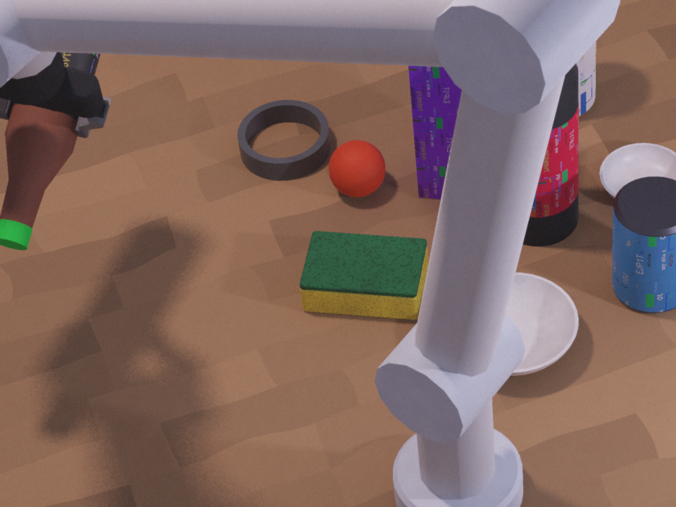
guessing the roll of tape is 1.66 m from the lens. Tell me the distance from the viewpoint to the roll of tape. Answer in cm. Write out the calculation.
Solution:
Real size: about 8.9 cm
Edge pixels: (239, 146), (328, 133)
Size in the image = sqrt((328 - 239)^2 + (146 - 133)^2) = 90 px
Focal length: about 2060 px
Depth = focal length * real size / size in the image = 2060 * 8.9 / 90 = 203.7 cm
